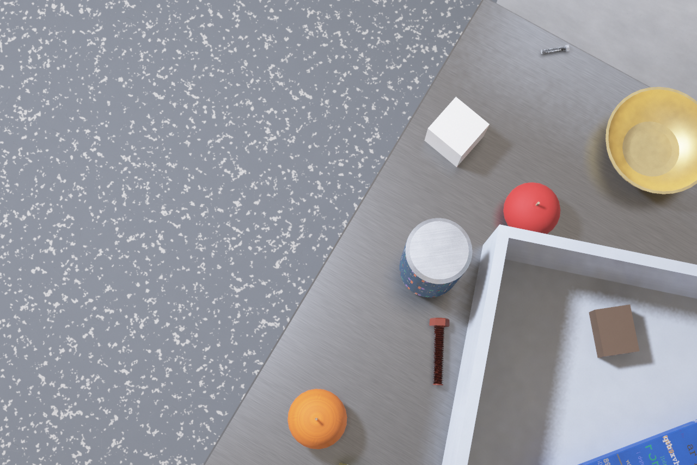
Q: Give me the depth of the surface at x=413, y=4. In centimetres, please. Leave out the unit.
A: 184.8
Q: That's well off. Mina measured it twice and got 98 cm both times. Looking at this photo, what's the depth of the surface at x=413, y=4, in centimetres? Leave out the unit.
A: 98
